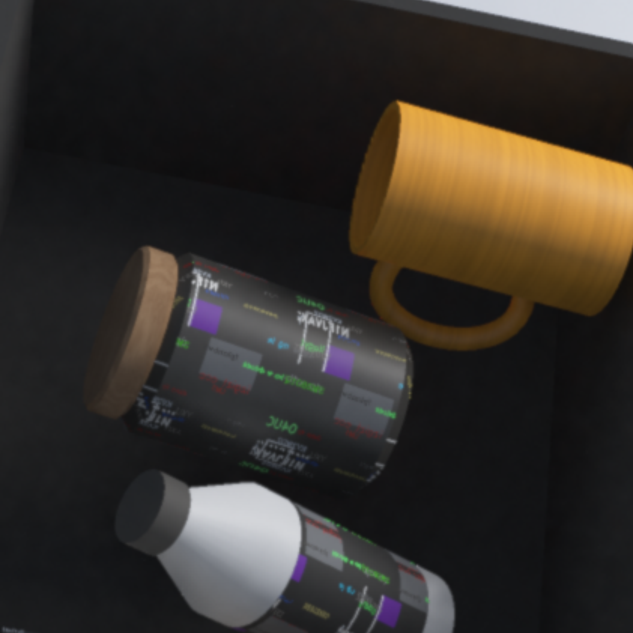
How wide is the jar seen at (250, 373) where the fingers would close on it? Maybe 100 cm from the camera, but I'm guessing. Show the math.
Distance ≈ 79.3 cm
Endpoints: (222, 461), (280, 285)
Apparent size = √((280 − 222)² + (461 − 285)²) = 185 px
Focal length ≈ 1900 px
Real size = distance × apparent size / focal length = 79.3 × 185 / 1900 = 7.7 cm
